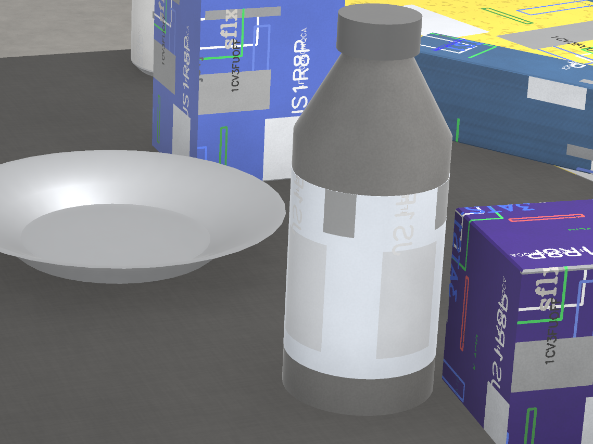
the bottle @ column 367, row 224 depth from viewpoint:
66 cm
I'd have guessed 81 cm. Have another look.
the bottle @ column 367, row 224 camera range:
66 cm
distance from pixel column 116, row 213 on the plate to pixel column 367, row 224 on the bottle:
23 cm
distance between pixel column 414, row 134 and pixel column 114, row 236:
22 cm
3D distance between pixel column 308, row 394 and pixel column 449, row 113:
33 cm
